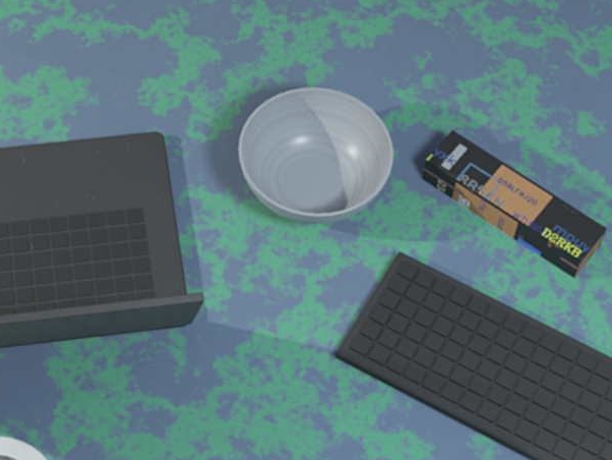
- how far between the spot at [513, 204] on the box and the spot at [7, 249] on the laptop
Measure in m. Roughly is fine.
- It comes to 0.5 metres.
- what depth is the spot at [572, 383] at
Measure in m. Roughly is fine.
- The camera is 1.6 metres from the spot at [572, 383].
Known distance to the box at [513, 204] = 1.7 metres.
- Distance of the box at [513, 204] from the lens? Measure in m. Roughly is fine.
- 1.7 metres, going by the figure you gave.
